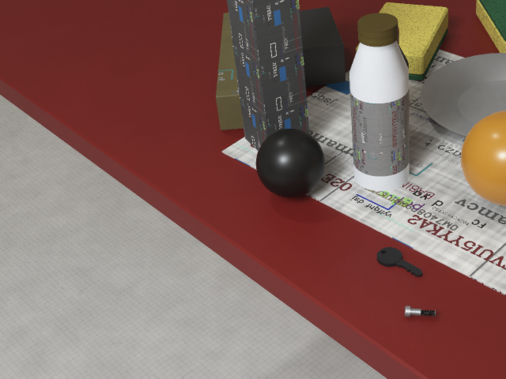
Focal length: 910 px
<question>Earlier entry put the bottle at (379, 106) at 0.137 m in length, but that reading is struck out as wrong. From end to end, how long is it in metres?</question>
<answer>Approx. 0.147 m</answer>
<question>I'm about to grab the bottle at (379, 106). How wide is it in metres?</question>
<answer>Approx. 0.045 m</answer>
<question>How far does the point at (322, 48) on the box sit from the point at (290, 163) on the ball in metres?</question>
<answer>Approx. 0.194 m</answer>
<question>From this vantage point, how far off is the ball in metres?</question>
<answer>Approx. 0.718 m</answer>
